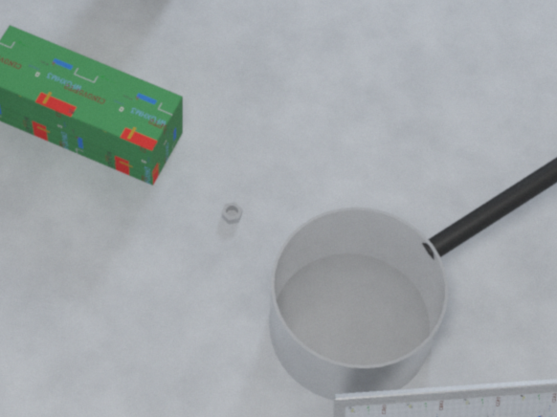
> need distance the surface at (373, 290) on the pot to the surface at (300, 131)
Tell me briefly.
Just about 0.2 metres.
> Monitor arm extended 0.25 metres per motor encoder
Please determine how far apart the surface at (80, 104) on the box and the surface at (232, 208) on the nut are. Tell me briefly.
I get 0.19 metres.
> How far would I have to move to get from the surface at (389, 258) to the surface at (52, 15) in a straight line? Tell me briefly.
approx 0.47 metres
